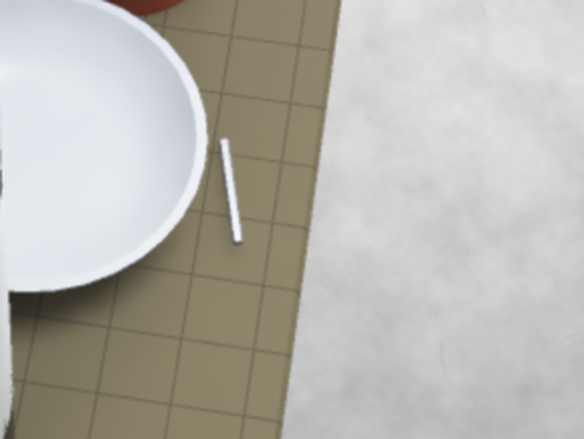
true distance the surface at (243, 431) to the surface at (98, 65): 0.129 m
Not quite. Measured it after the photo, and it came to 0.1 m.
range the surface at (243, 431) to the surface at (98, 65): 0.1 m
